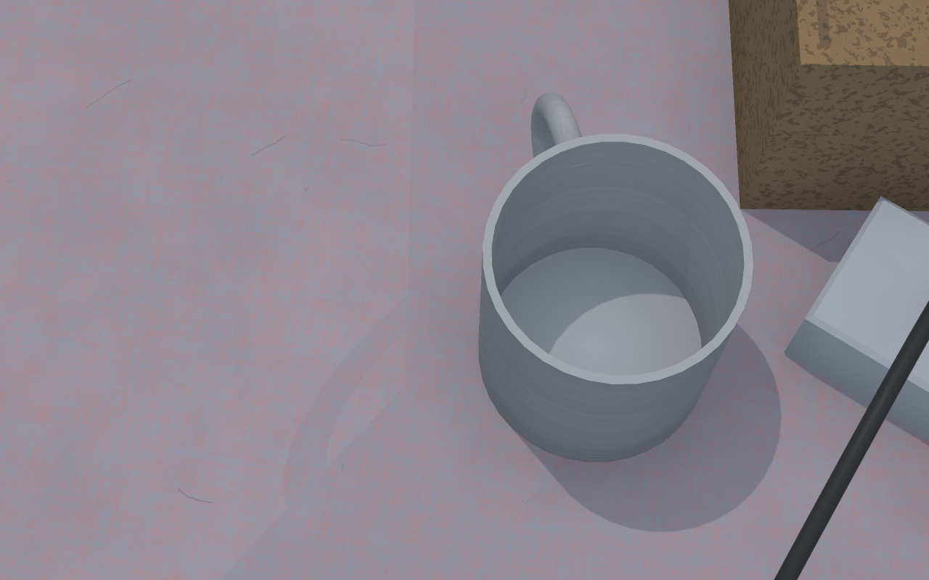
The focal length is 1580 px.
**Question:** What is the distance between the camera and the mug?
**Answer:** ~622 mm

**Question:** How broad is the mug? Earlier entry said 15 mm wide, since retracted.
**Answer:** ~86 mm

